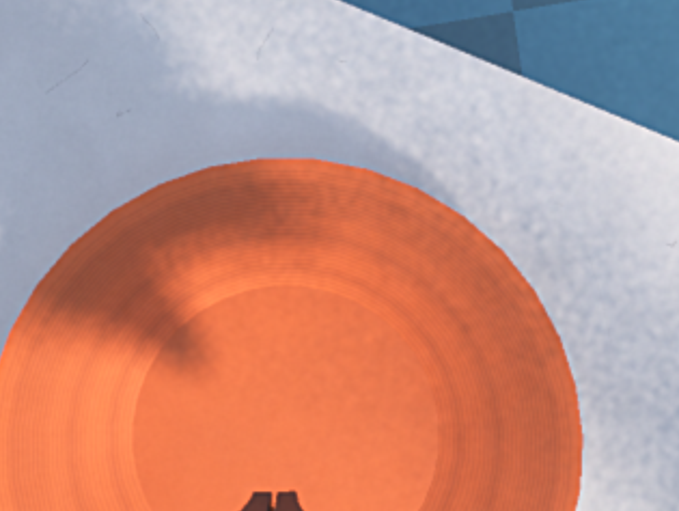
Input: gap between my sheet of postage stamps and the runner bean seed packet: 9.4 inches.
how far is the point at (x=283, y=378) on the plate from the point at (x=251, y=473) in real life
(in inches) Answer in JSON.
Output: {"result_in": 1.2}
